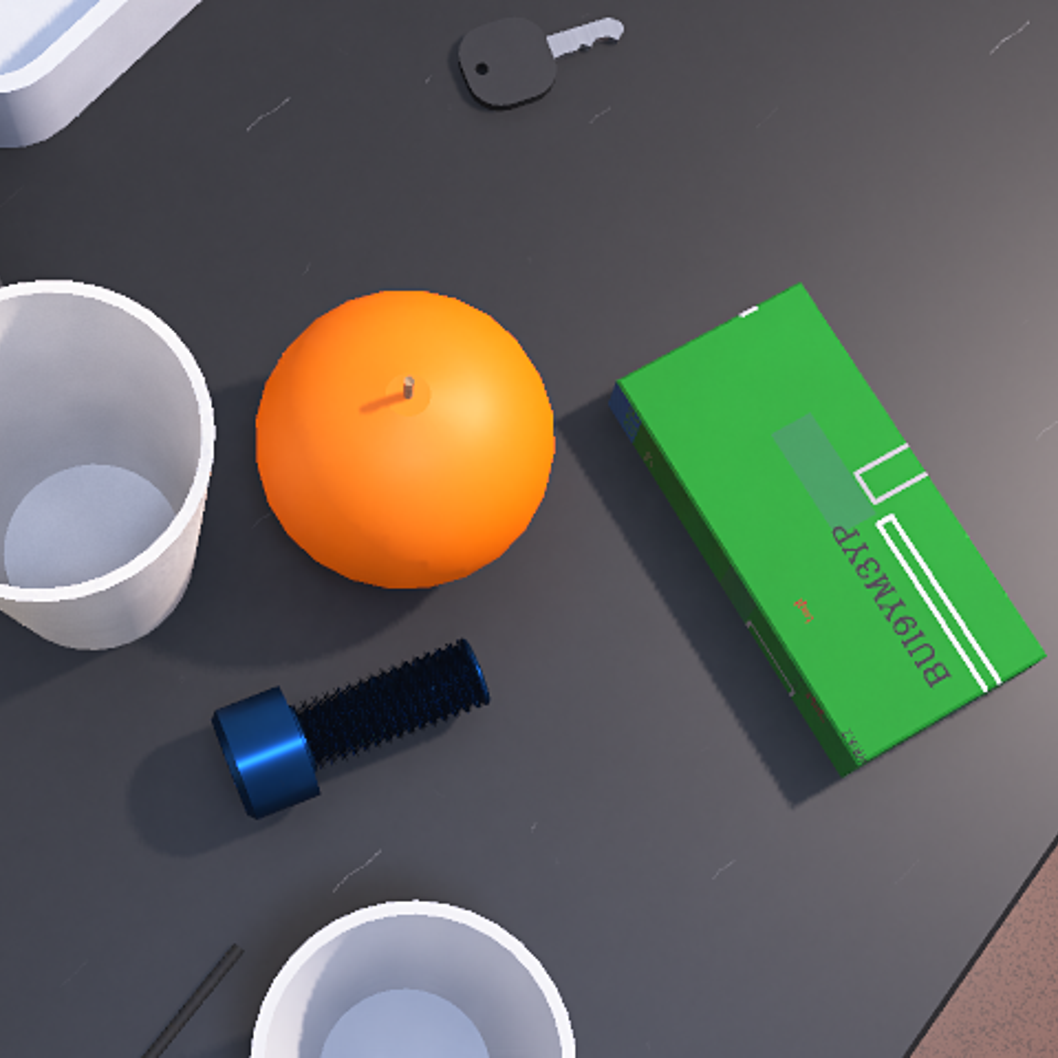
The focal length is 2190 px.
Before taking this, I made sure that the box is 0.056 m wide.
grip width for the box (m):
0.056
